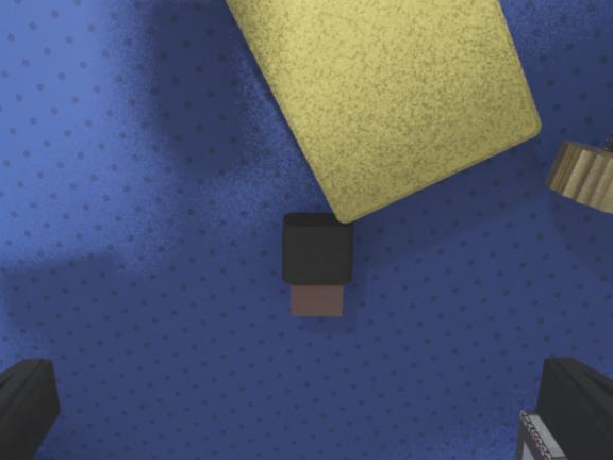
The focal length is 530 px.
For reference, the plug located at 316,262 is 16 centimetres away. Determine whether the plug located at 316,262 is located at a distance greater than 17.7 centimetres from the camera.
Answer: no
